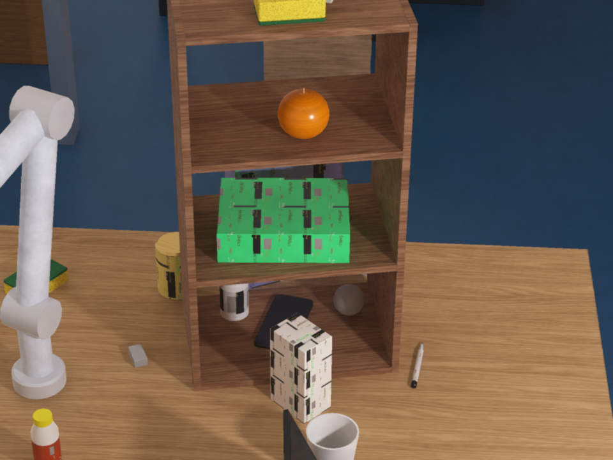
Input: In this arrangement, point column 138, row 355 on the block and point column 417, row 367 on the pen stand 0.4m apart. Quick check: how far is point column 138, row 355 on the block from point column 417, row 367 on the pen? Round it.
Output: I get 0.4m.
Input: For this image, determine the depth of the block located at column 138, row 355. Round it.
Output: It's 2.2m away.
